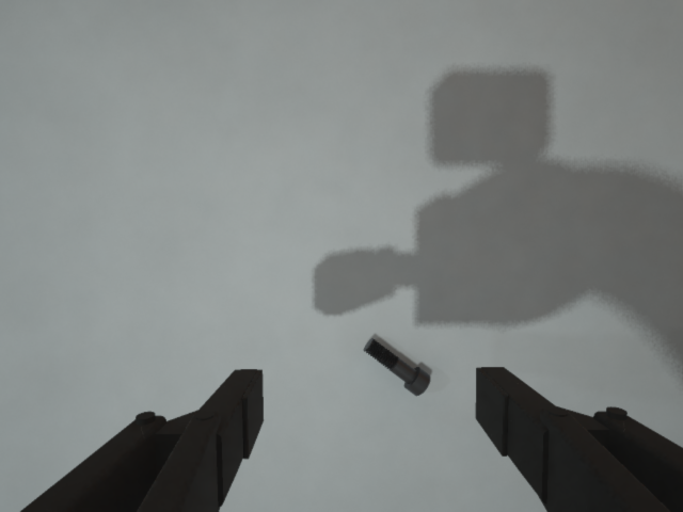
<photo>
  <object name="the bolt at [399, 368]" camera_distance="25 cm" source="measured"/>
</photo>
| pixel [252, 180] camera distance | 25.6 cm |
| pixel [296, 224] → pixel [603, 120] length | 20 cm |
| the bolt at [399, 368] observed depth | 25 cm |
